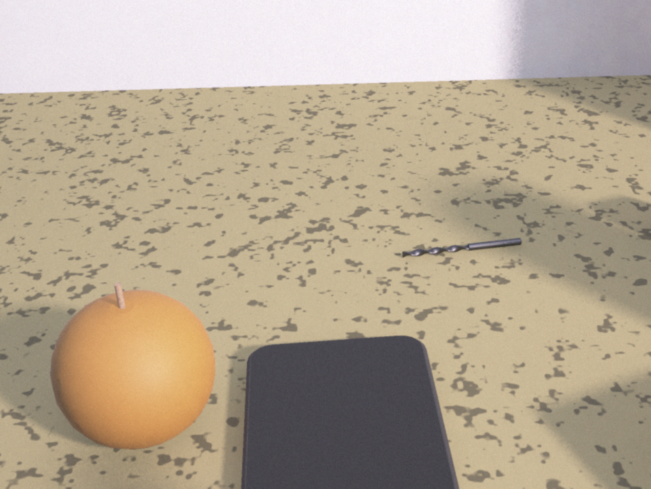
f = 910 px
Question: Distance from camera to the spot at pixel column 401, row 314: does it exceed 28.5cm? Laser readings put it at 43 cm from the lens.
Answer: yes

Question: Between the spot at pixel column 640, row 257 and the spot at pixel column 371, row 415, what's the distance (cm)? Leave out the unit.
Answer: 18.6

